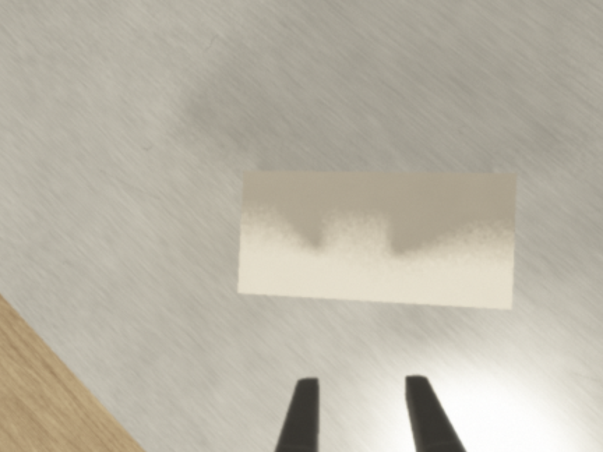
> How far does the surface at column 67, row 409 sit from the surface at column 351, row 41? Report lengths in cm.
108.1 cm
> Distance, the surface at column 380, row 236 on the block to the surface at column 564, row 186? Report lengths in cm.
9.2 cm
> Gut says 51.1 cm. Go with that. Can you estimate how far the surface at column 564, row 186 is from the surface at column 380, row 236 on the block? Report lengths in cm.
9.2 cm
